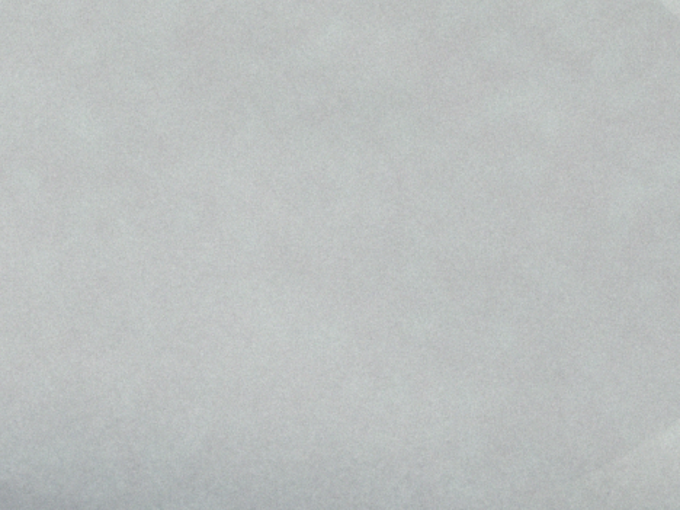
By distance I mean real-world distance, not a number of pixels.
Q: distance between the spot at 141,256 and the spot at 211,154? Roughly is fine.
Roughly 0.02 meters.
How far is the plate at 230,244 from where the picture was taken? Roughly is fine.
Roughly 0.26 meters.
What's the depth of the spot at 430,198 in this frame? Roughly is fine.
Roughly 0.27 meters.
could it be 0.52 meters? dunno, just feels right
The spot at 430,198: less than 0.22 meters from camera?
No.
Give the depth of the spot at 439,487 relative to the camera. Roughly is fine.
Roughly 0.24 meters.
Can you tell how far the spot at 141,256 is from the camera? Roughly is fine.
Roughly 0.26 meters.
